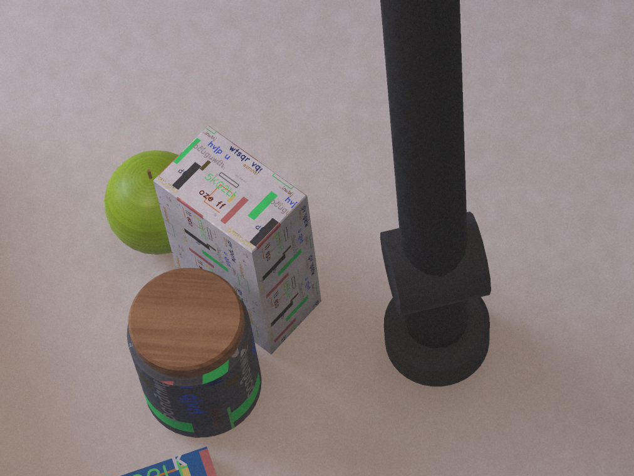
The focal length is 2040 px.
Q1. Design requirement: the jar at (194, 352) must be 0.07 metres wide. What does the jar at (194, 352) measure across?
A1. about 0.08 metres

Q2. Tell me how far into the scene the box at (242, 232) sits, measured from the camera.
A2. about 1.39 metres

